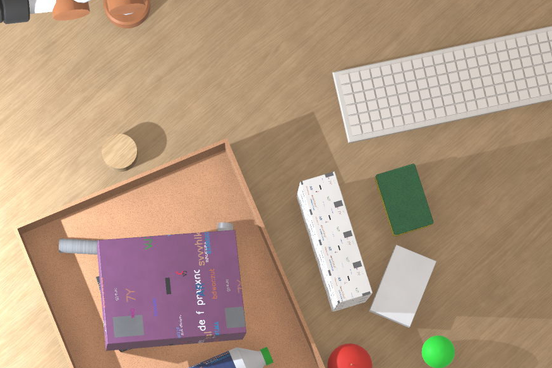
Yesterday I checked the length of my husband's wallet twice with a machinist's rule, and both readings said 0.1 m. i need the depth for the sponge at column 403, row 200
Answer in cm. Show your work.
Physical size ≈ 11.3 cm
Edge pixels: (394, 169), (413, 231)
Size in pixels = √((413 - 394)² + (231 - 169)²) = 65 px
Focal length ≈ 1830 px
Distance = focal length · physical size / size in pixels = 1830 · 11.3 / 65 = 318.1 cm
